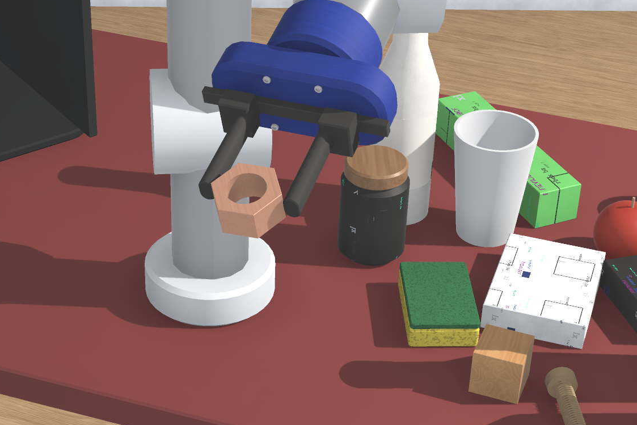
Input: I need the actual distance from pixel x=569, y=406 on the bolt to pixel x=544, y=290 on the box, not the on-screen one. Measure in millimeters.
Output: about 146mm
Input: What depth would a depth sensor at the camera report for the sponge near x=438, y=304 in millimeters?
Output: about 1237mm
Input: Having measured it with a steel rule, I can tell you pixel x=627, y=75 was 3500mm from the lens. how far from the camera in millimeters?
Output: 3500mm
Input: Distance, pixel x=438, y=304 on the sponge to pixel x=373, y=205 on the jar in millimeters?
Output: about 111mm
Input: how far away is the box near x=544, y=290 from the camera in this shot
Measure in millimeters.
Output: about 1272mm
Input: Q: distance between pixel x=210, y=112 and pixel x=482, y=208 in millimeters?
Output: about 309mm
